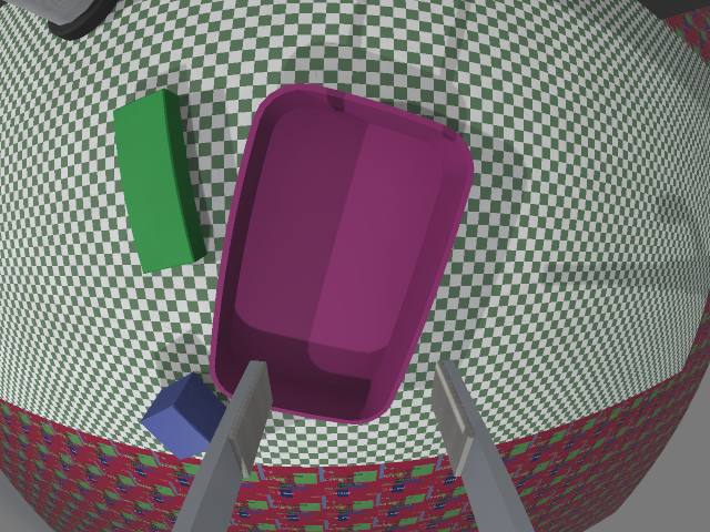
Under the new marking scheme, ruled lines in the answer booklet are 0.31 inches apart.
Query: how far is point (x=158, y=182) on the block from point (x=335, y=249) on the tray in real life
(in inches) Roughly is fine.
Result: Approx. 5 inches
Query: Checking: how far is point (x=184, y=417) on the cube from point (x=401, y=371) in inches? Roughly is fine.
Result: Approx. 7 inches
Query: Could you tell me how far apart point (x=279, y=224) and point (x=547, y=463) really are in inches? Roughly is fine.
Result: Approx. 100 inches
